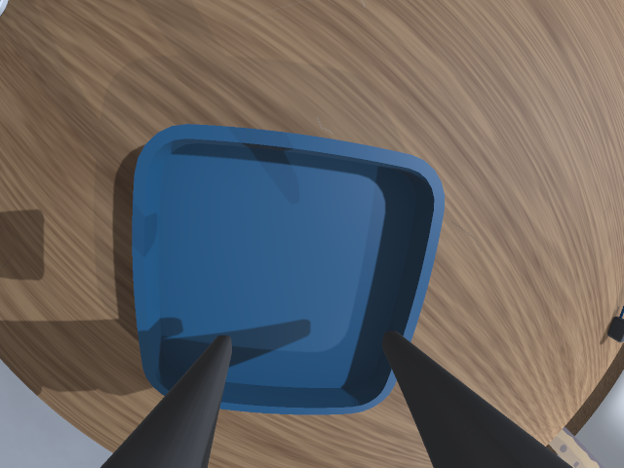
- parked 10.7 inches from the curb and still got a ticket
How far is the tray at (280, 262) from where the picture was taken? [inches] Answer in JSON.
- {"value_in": 4.9}
